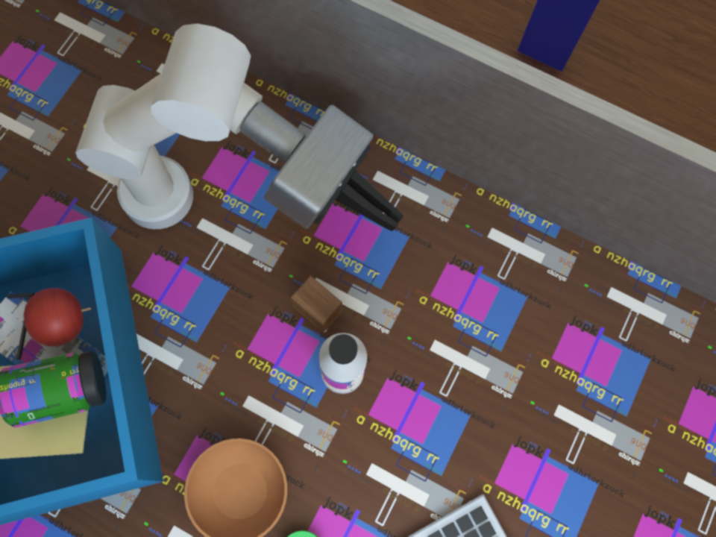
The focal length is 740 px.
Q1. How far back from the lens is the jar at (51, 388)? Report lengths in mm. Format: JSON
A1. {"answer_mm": 769}

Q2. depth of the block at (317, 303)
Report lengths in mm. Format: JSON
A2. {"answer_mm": 900}

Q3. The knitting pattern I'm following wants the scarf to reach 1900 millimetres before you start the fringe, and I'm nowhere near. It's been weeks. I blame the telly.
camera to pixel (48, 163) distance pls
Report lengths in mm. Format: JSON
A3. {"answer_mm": 1000}

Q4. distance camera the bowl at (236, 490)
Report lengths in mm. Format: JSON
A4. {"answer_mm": 881}

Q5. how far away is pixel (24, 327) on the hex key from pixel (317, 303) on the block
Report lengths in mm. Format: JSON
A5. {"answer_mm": 335}

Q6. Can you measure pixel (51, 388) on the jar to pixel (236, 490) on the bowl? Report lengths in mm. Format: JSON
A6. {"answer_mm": 249}

